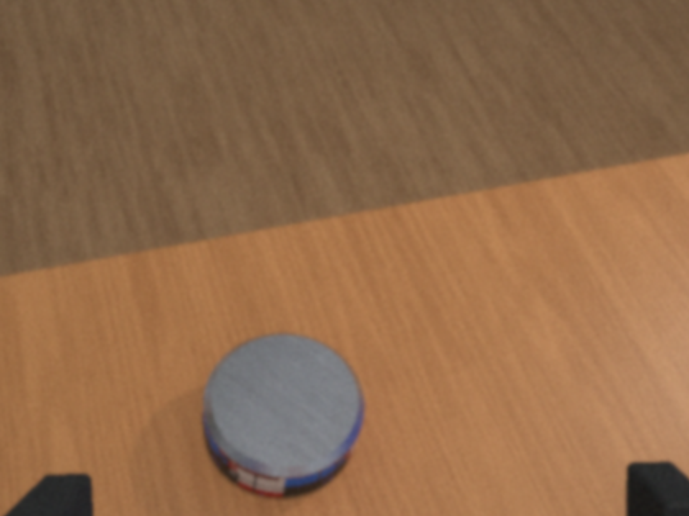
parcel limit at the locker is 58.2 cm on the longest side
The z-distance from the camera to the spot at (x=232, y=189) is 172.9 cm.
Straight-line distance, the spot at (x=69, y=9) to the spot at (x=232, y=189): 64.2 cm.
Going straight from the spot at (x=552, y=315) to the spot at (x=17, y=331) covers 32.4 cm.
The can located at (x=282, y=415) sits 45.1 cm from the camera.
